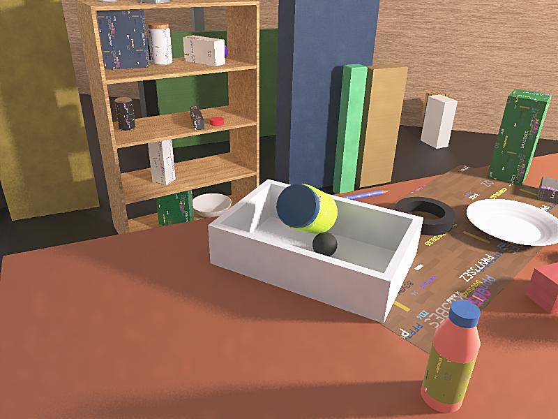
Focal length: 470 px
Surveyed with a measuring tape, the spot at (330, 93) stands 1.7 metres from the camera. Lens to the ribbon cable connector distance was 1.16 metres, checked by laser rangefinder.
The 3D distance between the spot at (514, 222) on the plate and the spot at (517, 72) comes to 2 metres.
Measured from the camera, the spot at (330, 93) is 1.7 metres away.
